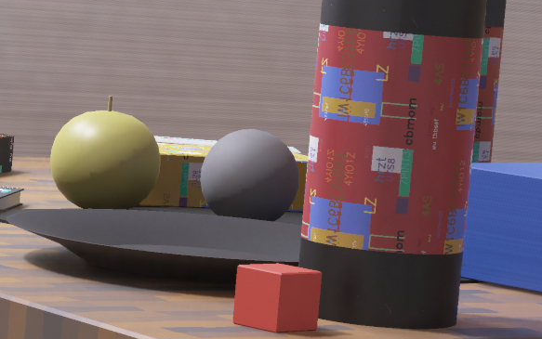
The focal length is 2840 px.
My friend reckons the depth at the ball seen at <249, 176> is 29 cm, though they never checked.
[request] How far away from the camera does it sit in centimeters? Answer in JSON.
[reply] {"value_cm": 188}
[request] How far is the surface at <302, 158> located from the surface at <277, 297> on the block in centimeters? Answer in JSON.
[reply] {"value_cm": 65}
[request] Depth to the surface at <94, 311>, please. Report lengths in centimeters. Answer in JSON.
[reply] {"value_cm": 146}
